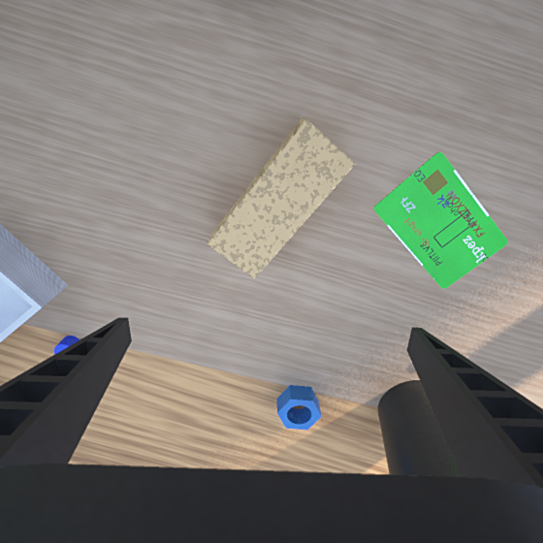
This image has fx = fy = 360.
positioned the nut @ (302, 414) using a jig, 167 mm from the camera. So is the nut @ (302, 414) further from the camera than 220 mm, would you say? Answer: no
